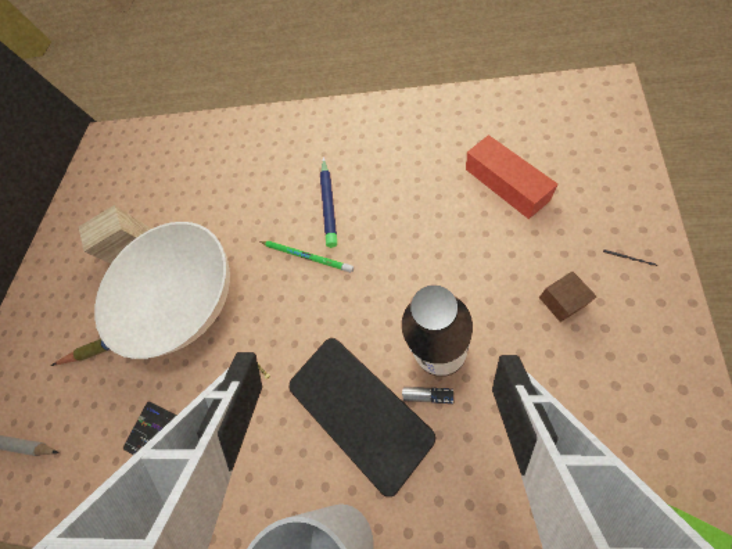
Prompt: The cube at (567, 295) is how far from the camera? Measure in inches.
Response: 13.6 in

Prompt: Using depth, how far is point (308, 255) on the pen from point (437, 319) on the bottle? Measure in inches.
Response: 10 in

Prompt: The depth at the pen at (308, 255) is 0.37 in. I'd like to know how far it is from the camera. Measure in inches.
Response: Roughly 17.7 in. The 0.37 in figure must have the wrong number or unit.

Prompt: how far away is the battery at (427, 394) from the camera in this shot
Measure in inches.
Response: 14.1 in

